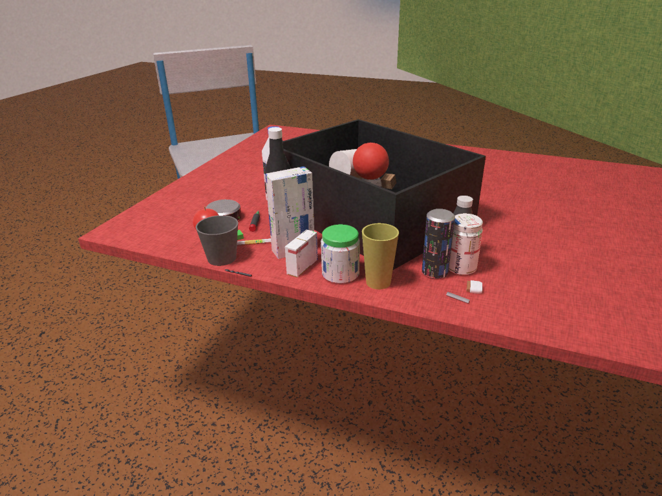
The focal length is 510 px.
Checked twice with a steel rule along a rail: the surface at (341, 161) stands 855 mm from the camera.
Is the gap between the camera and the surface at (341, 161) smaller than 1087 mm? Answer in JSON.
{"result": true}

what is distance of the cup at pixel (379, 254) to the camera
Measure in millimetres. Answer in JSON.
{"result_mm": 668}

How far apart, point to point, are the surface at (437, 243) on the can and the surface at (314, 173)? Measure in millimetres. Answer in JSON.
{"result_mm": 233}

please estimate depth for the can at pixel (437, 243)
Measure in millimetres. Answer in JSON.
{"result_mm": 691}

